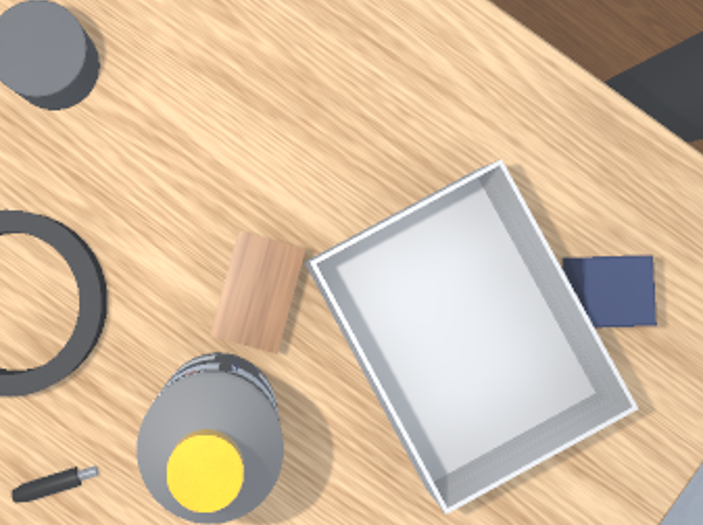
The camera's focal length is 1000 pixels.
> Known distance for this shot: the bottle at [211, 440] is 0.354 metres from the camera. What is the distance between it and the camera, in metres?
0.354 metres
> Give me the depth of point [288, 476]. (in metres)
0.506 metres
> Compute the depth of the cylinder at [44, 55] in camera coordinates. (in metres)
0.451 metres
